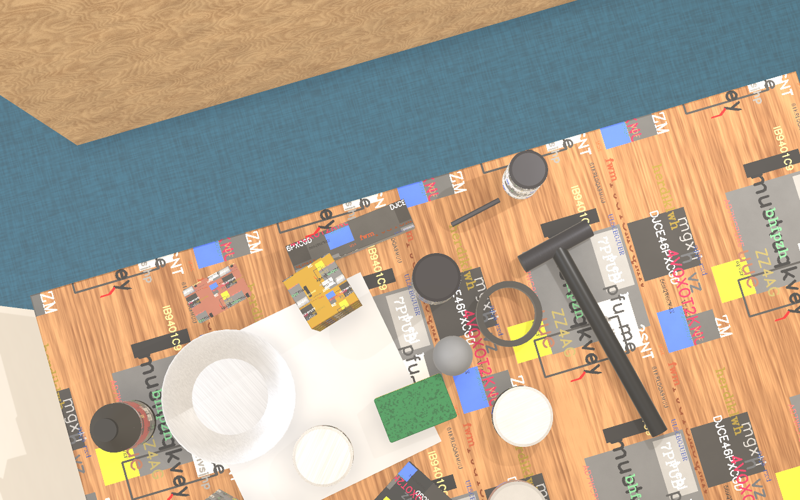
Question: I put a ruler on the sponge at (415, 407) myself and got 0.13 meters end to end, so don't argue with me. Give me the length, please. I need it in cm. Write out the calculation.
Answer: Real size = 13.0 cm (as stated)
So the length is 13.0 cm.
